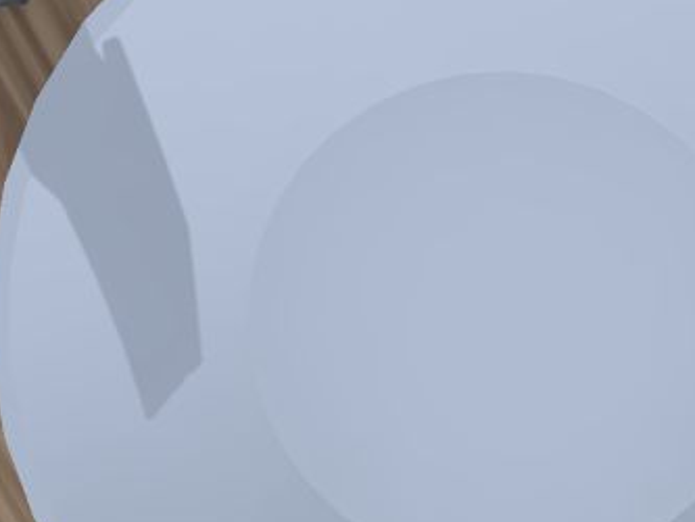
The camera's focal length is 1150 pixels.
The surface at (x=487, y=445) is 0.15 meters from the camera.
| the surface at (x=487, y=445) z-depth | 0.15 meters |
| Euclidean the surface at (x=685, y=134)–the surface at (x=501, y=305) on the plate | 0.03 meters |
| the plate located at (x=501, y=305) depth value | 0.15 meters |
